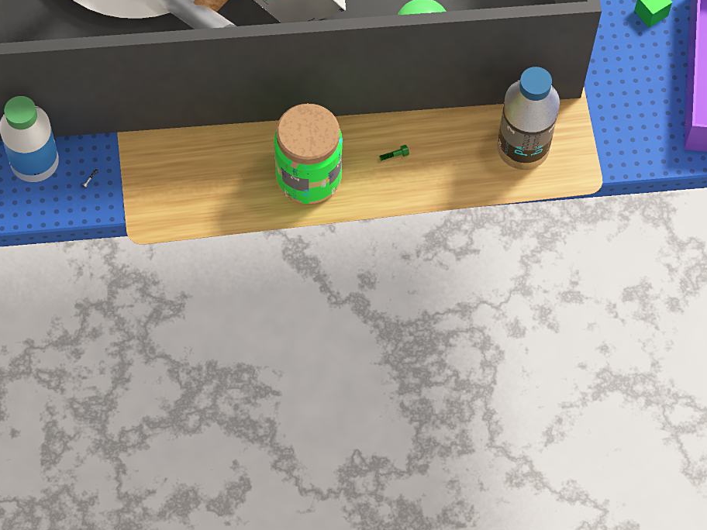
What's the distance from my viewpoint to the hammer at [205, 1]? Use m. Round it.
2
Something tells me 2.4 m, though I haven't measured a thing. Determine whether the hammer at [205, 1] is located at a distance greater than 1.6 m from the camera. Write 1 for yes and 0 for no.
1
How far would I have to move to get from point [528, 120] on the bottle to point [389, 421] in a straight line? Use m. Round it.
1
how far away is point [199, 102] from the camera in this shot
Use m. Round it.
2
